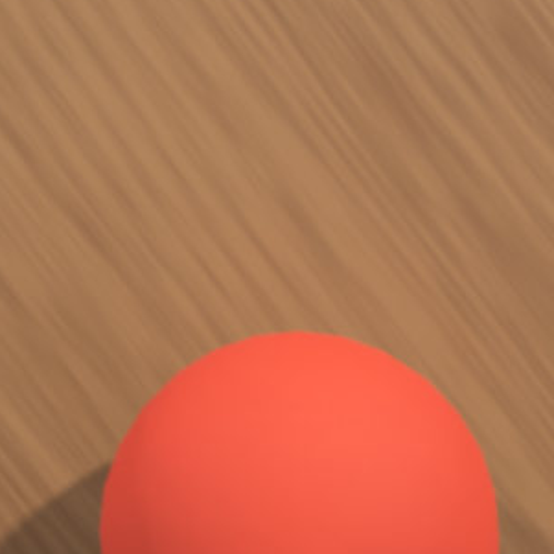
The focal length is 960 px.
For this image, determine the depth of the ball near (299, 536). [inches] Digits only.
4.4

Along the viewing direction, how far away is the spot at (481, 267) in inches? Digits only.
6.6

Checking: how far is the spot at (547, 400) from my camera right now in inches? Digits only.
6.6

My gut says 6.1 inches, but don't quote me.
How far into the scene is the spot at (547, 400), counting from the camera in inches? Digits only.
6.6

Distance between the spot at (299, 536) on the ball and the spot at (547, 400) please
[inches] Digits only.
2.8

